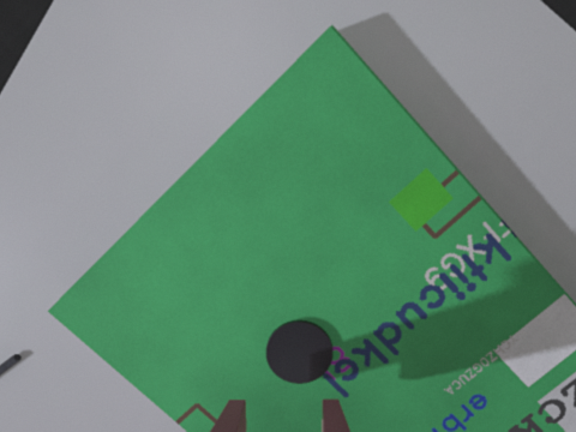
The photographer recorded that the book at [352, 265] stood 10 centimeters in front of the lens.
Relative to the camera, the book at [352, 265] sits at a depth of 10 centimeters.
